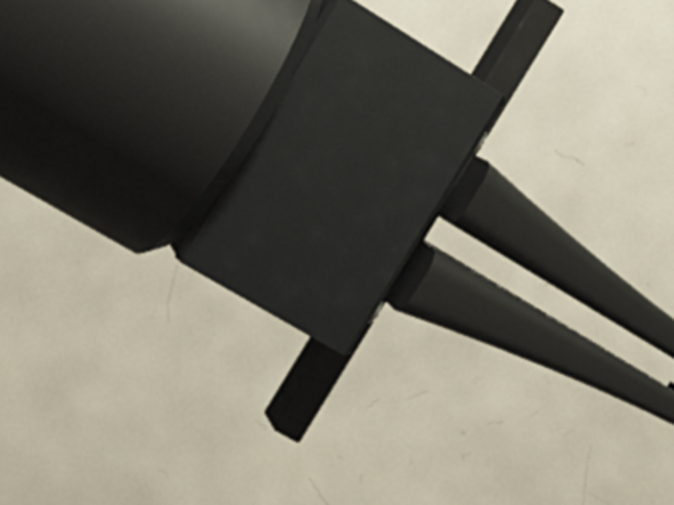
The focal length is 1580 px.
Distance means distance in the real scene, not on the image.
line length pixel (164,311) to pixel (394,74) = 284 millimeters
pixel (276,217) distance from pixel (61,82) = 43 millimeters
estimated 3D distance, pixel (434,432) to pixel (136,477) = 101 millimeters
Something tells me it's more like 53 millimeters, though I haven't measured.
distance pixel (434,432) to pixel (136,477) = 101 millimeters
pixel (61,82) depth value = 242 millimeters
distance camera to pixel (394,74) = 262 millimeters
